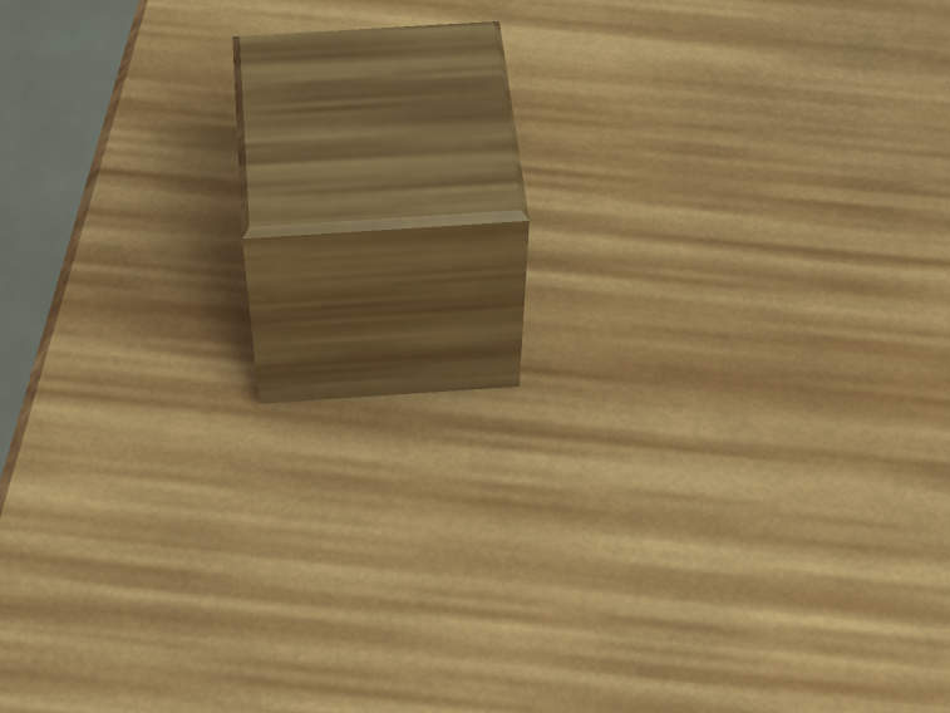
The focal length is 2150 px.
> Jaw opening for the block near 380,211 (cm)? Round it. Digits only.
3
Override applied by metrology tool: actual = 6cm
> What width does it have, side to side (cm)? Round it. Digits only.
6
